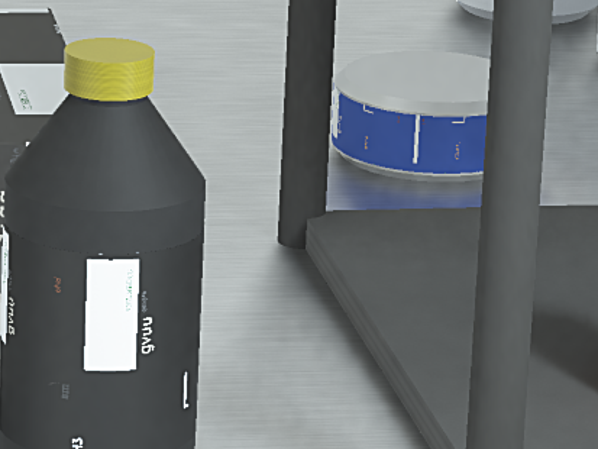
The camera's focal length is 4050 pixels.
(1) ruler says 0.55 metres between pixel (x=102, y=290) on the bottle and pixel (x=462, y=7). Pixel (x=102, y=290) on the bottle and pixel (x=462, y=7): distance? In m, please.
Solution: I get 0.55 metres.
